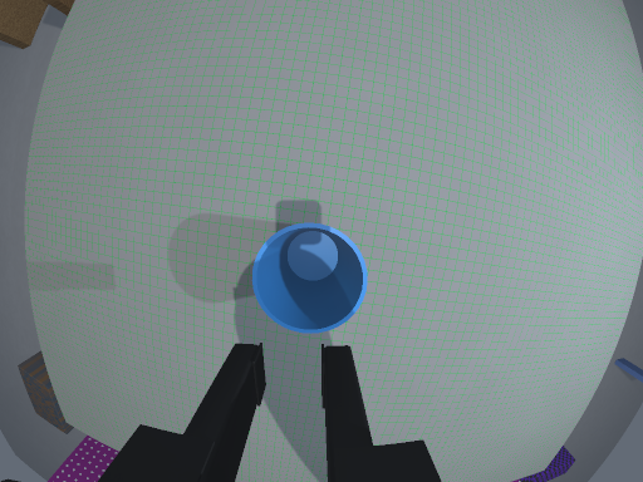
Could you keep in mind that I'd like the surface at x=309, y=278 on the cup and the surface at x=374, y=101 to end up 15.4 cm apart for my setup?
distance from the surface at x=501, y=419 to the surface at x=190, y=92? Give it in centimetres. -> 58.1 centimetres
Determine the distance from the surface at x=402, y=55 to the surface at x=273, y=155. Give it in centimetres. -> 16.6 centimetres
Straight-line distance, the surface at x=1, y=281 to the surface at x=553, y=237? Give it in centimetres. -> 299.4 centimetres
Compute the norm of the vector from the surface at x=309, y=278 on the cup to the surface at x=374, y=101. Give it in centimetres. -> 17.9 centimetres
